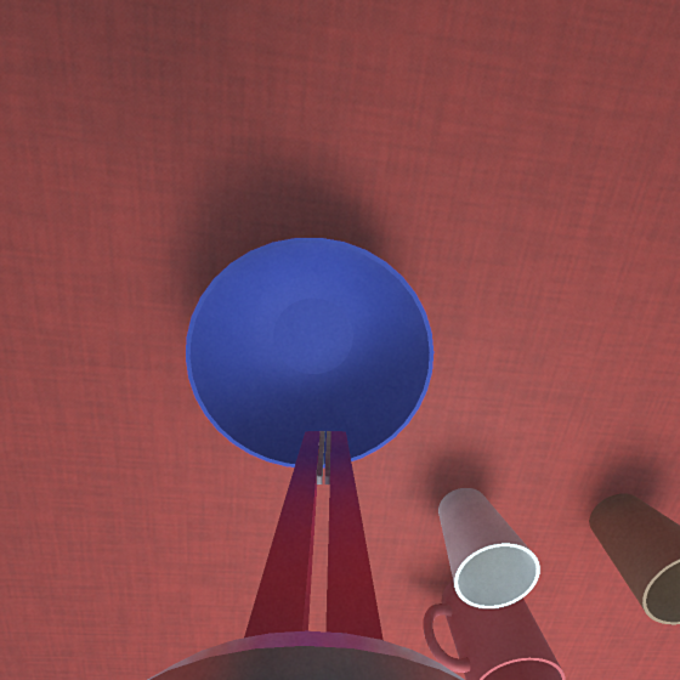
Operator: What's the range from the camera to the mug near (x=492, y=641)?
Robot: 33.6 cm
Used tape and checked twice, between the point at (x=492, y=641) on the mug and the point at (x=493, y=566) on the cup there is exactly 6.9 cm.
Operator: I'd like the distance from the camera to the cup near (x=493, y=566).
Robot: 33.8 cm
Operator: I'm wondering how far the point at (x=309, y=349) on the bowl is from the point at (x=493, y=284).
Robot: 16.4 cm
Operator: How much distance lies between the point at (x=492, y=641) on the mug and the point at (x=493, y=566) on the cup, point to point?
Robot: 6.9 cm
